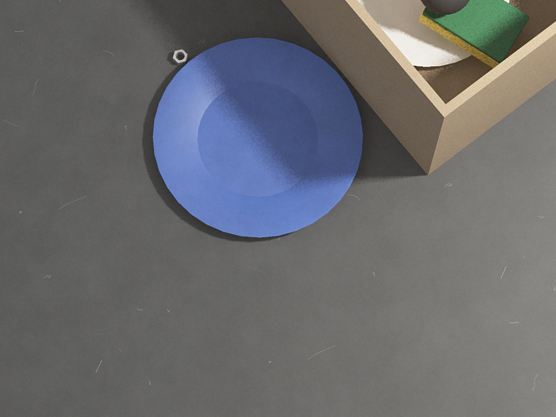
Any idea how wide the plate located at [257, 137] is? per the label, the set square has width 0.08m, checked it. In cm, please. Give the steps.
Depth: about 315.0 cm
Edges: (157, 112), (359, 162)
Size in the image = sqrt((359 - 157)^2 + (162 - 112)^2) = 208 px
Focal length: about 2620 px
True size = depth * size in the image / focal length = 315.0 * 208 / 2620 = 25.0 cm
